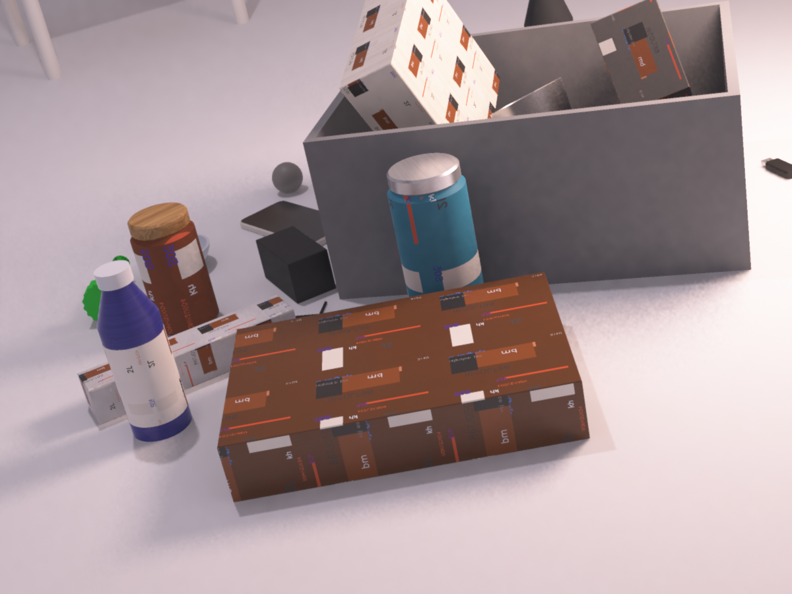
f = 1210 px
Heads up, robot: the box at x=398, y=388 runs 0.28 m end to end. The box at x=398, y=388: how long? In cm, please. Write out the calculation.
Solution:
True size ≈ 28.0 cm (as stated)
There's nothing to calculate: the length is 28.0 cm.
